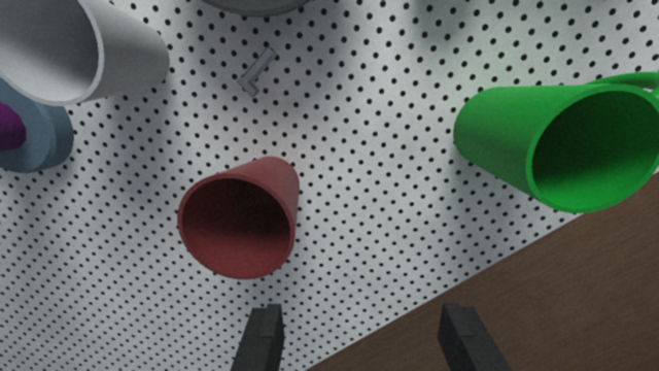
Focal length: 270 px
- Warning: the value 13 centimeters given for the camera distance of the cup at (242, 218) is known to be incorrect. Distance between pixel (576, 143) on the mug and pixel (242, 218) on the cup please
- roughly 26 centimeters
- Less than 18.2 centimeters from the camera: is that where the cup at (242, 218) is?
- no
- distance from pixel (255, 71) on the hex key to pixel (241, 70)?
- roughly 1.7 centimeters
